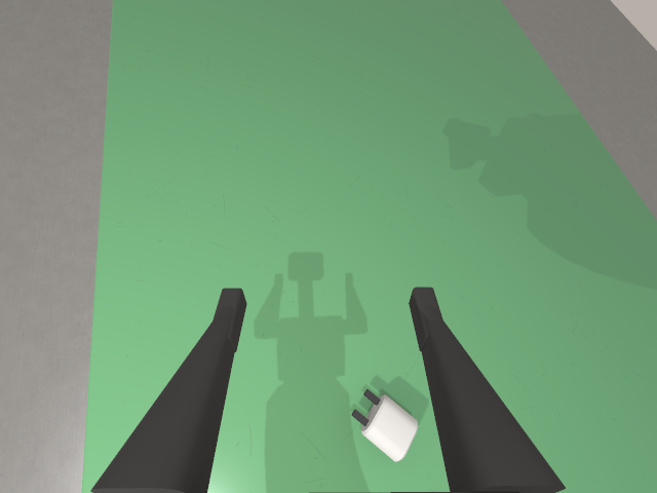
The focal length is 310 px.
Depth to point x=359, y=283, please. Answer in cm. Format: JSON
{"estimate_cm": 37.4}
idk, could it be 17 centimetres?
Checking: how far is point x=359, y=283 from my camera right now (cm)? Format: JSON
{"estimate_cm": 37.4}
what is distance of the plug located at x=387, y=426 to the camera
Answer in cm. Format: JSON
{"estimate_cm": 29}
